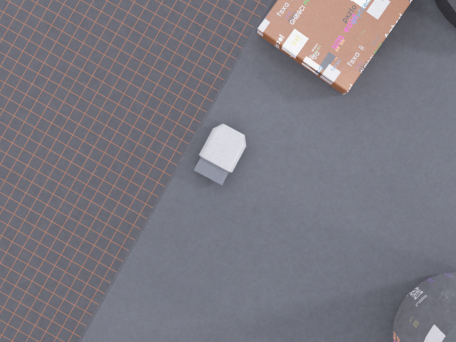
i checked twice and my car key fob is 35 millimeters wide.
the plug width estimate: 25 millimeters.
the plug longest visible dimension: 36 millimeters.
